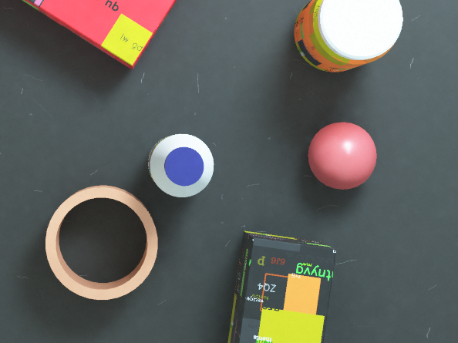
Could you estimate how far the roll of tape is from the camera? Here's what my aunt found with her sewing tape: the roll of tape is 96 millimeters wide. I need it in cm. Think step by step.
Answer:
Physical size = 9.6 cm (your figure)
Endpoints: (45, 242), (157, 242)
Size in pixels = 157 − 45 = 112 px
Focal length ≈ 1210 px
Distance from the camera = focal length × physical size / size in pixels = 1210 × 9.6 / 112 = 103.7 cm
